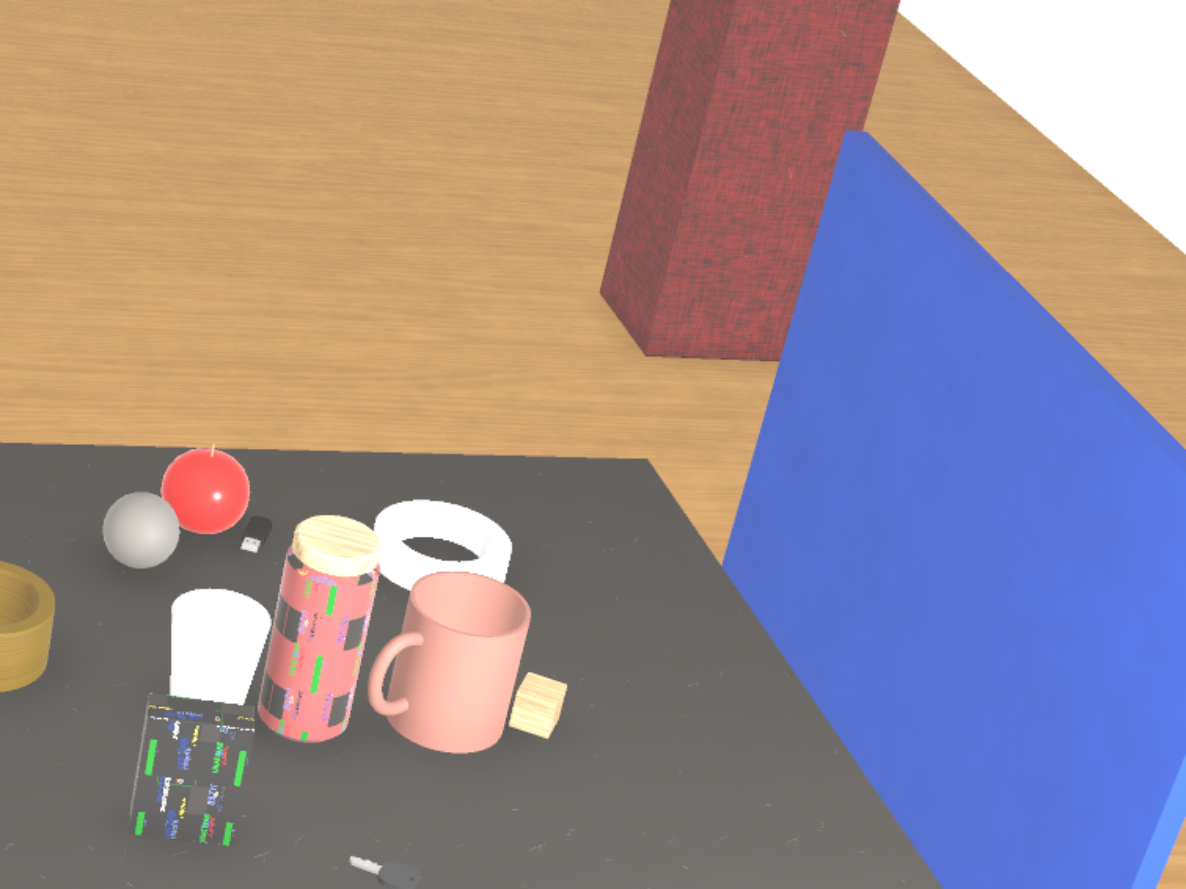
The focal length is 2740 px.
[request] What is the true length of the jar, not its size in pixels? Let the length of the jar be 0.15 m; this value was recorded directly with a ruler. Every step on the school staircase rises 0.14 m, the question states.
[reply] 0.15 m
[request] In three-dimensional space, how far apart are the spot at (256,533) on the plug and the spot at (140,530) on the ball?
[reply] 0.12 m
